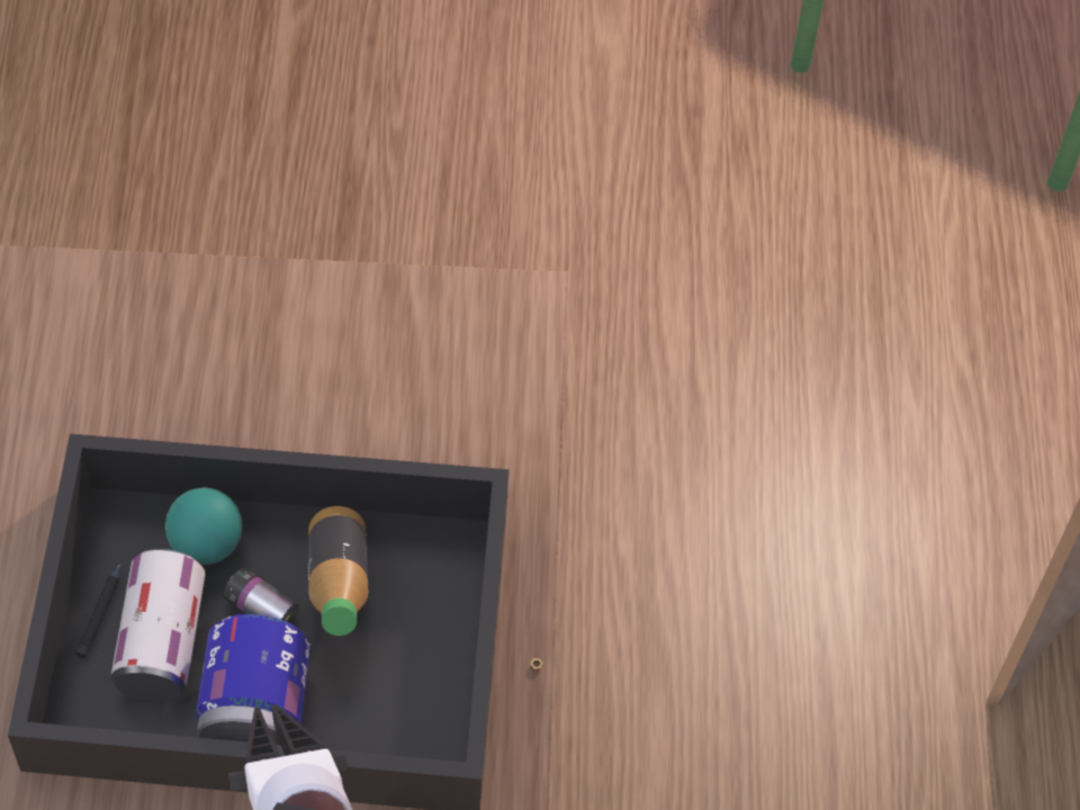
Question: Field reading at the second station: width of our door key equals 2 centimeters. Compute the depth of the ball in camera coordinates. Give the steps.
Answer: Actual size ~ 6.8 cm
Edge pixels: (171, 506), (238, 543)
Size in the image = sqrt((238 - 171)**2 + (543 - 506)**2) = 77 px
Focal length ~ 2380 px
Distance = focal length * actual size / size in the image = 2380 * 6.8 / 77 = 210.2 cm
